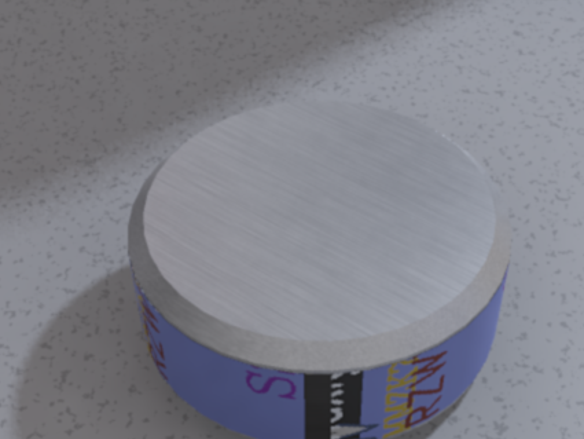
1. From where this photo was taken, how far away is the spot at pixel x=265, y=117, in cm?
24 cm
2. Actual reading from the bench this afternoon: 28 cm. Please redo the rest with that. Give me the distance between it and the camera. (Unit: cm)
28 cm
